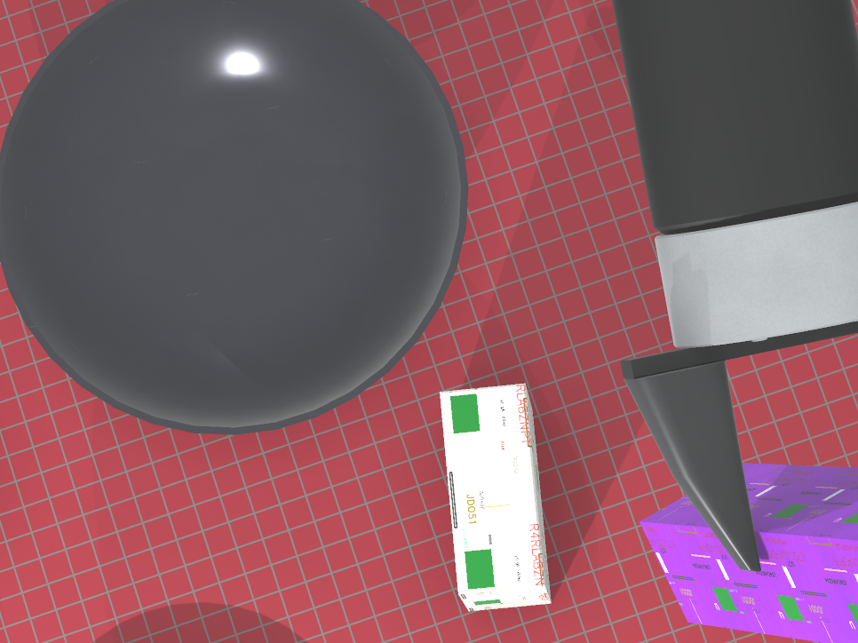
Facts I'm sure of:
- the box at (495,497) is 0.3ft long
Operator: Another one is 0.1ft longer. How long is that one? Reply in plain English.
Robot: Going by the figure you gave, it's 0.4ft.
